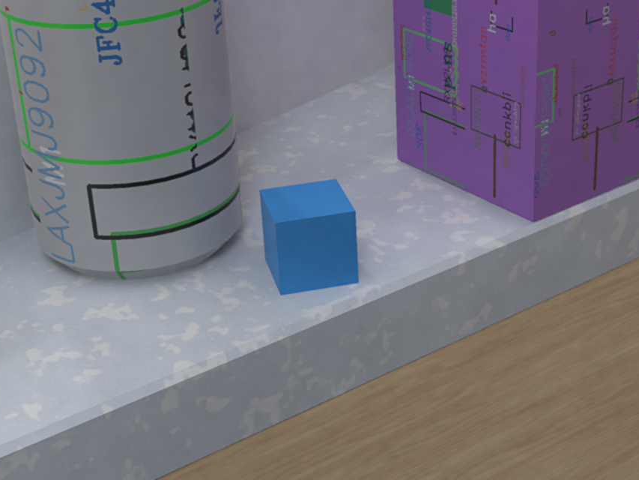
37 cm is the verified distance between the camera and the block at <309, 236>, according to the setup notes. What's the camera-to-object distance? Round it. 37 cm
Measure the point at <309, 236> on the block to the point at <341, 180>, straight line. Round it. 8 cm
